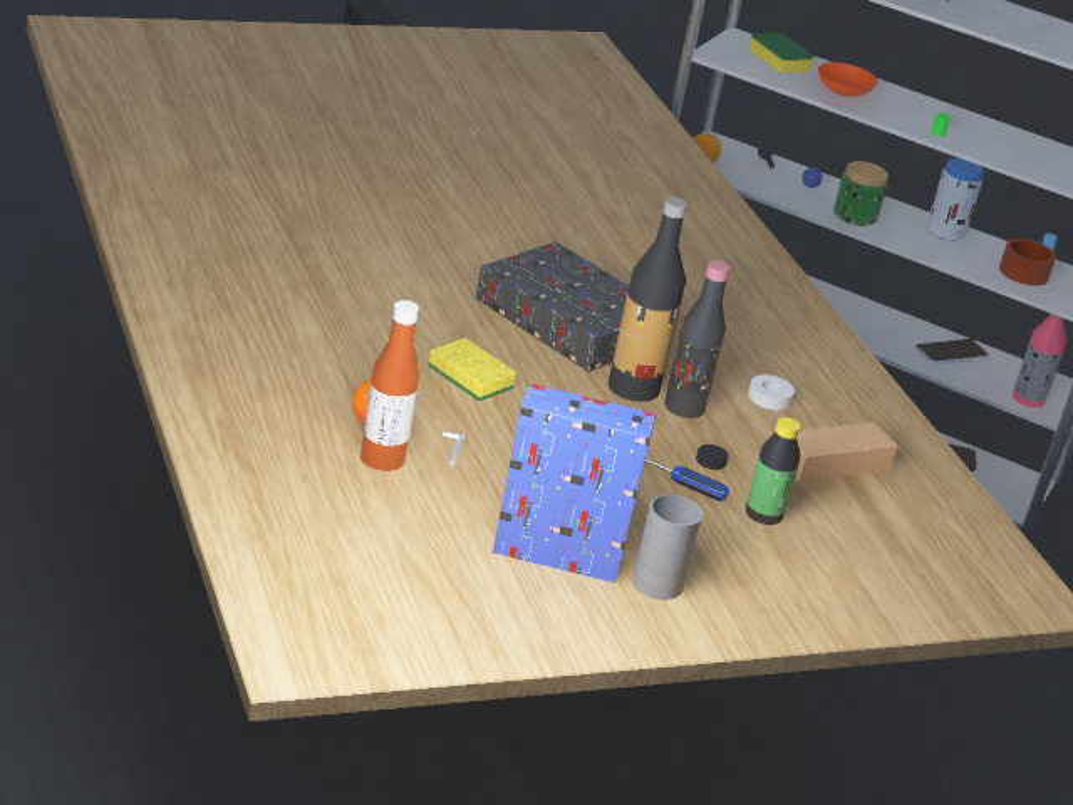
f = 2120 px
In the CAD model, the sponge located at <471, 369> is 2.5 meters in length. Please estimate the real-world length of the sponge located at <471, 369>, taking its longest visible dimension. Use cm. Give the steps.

2.5 meters can't be right, so I'll go by the picture.
Depth ≈ 297.3 cm
Edges: (440, 347), (503, 391)
Size in the image = sqrt((503 - 440)^2 + (391 - 347)^2) = 77 px
True size = depth * size in the image / focal length = 297.3 * 77 / 2120 = 10.8 cm
